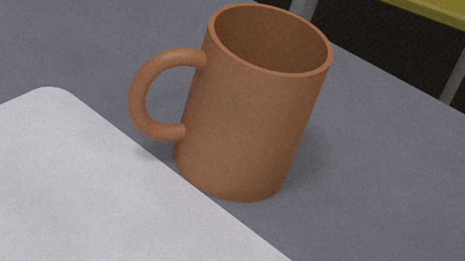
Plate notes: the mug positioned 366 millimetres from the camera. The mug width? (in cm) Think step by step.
Depth ≈ 36.6 cm (your figure)
Opposite edges: (145, 62), (306, 125)
Size in the image = √((306 − 145)² + (125 − 62)²) = 173 px
Focal length ≈ 840 px
Real size = depth × size in the image ÷ focal length = 36.6 × 173 ÷ 840 = 7.5 cm
